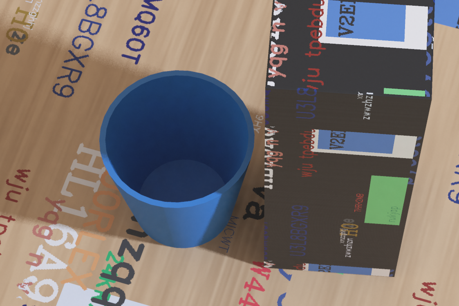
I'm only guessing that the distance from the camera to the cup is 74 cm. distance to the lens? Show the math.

Actual size ≈ 7.6 cm
Endpoints: (120, 192), (250, 115)
Size in pixels = √((250 - 120)² + (192 - 115)²) = 151 px
Focal length ≈ 1520 px
Distance = focal length × actual size / size in pixels = 1520 × 7.6 / 151 = 76.5 cm
